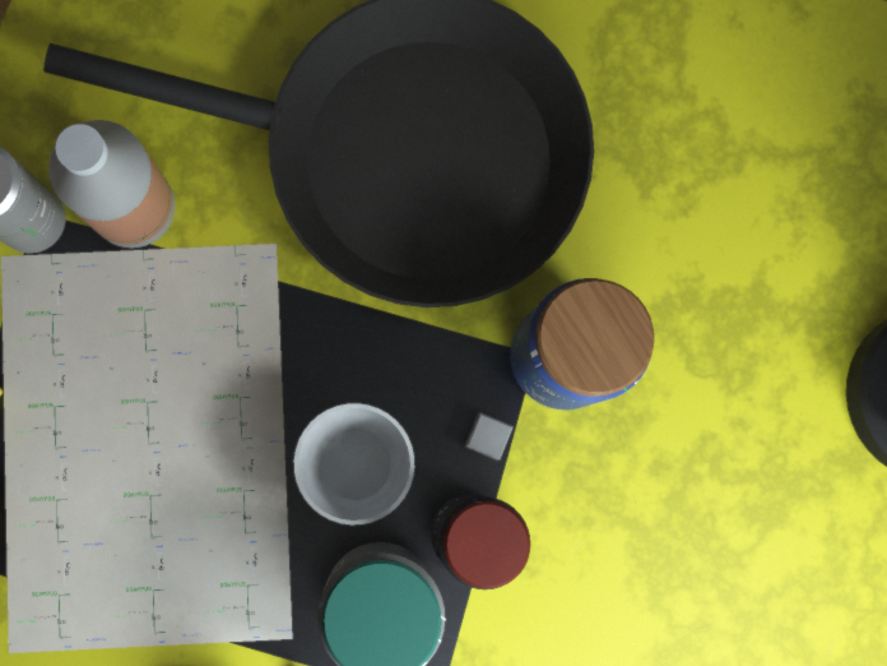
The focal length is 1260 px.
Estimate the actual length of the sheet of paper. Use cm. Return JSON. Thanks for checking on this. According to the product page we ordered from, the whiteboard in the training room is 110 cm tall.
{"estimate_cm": 29.6}
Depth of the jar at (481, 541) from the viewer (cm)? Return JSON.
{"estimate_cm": 80.9}
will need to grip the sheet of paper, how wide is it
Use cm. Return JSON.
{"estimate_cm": 21}
